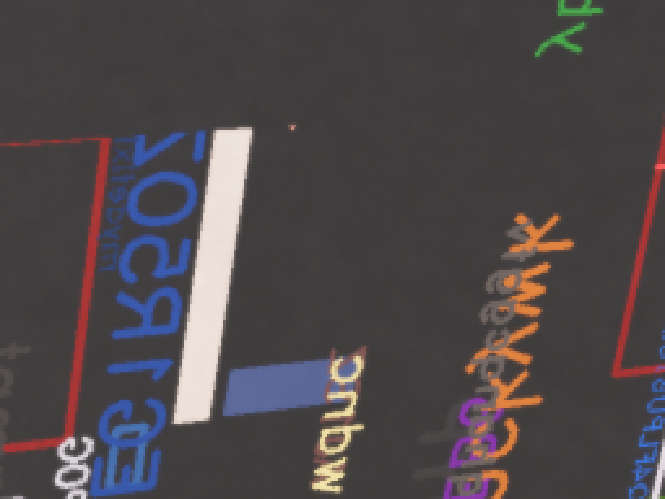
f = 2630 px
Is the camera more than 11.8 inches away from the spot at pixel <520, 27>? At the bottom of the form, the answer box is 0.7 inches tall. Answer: nope
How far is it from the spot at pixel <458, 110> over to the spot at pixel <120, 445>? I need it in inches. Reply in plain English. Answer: The 3D distance between the spot at pixel <458, 110> and the spot at pixel <120, 445> comes to 1.5 inches.
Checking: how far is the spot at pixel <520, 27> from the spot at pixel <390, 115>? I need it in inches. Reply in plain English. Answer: Straight-line distance, the spot at pixel <520, 27> to the spot at pixel <390, 115>: 0.5 inches.
